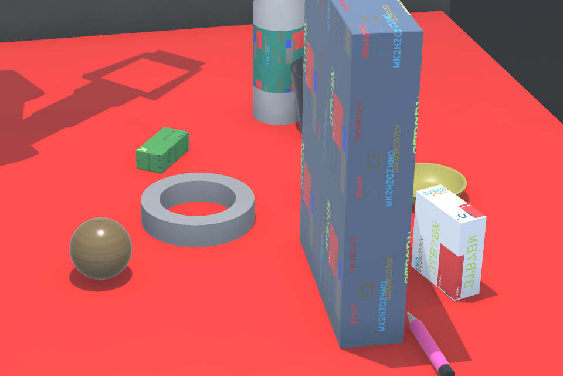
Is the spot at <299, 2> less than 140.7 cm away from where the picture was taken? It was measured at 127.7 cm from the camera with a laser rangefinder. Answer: Yep
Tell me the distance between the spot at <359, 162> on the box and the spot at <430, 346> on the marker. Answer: 15.6 cm
